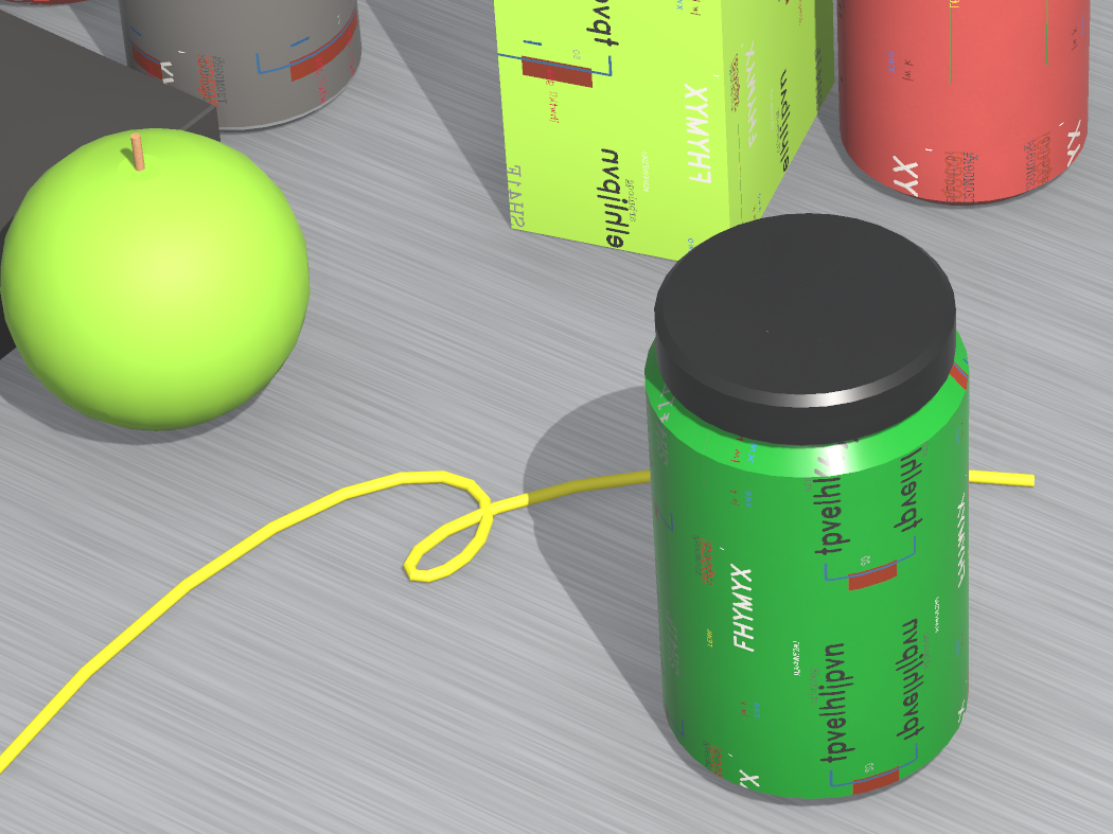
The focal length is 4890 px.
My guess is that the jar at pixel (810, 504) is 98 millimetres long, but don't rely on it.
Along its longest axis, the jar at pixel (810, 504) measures 139 millimetres.
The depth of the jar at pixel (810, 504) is 1092 millimetres.
